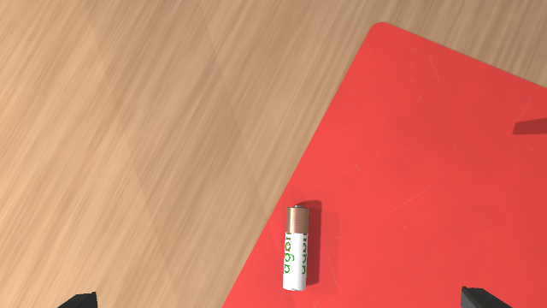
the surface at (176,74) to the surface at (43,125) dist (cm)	11.1
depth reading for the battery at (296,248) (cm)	22.3
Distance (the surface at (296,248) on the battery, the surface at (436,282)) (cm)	8.9
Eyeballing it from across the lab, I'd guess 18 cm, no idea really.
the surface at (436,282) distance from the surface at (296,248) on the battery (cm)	8.9
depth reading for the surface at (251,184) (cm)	24.9
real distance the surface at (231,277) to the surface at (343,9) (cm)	20.4
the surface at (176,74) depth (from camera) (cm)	27.1
